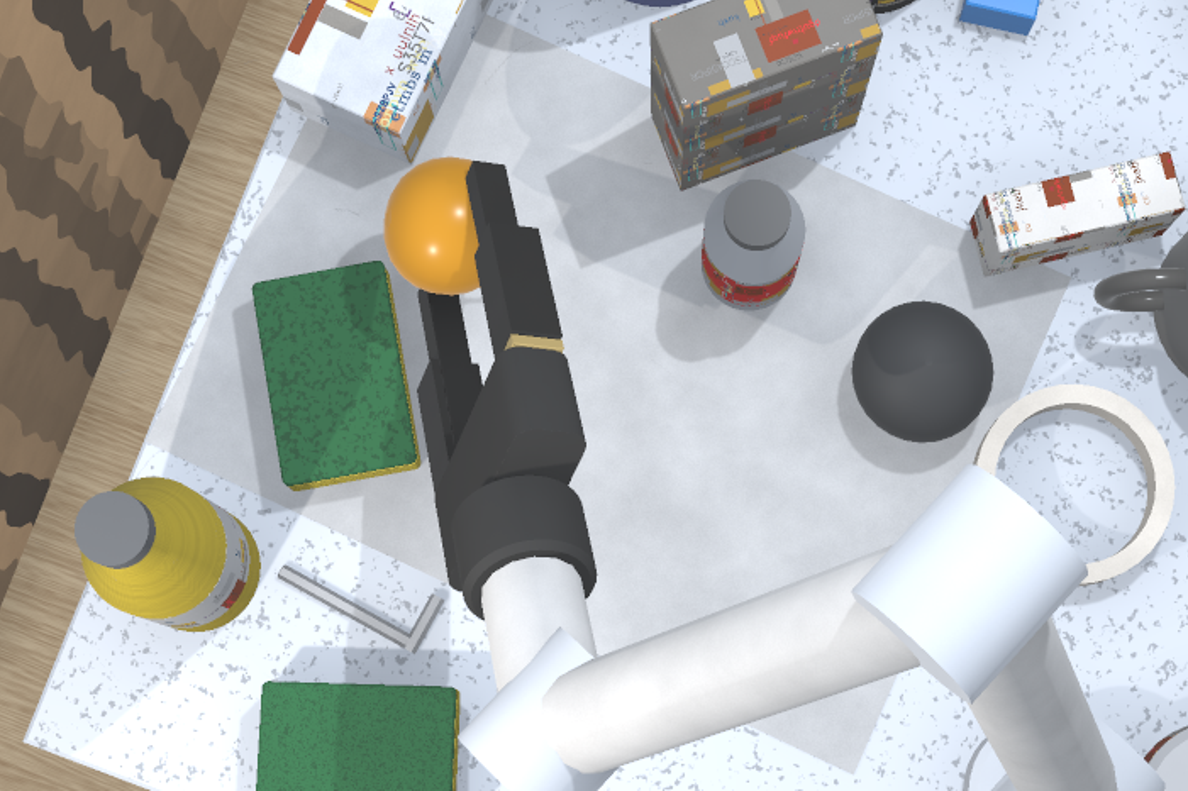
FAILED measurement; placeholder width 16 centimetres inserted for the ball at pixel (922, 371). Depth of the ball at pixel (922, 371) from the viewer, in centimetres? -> 138 centimetres.
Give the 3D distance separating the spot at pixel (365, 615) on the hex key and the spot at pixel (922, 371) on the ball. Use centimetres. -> 29 centimetres.
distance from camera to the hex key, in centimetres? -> 142 centimetres.
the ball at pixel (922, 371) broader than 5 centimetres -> Yes.
